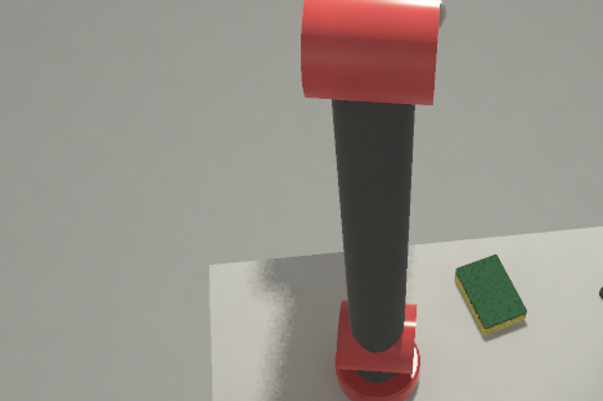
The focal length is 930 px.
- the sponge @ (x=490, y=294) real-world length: 0.1 metres
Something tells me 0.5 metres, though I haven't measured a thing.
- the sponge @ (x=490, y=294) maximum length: 0.1 metres
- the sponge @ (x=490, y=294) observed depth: 1.2 metres
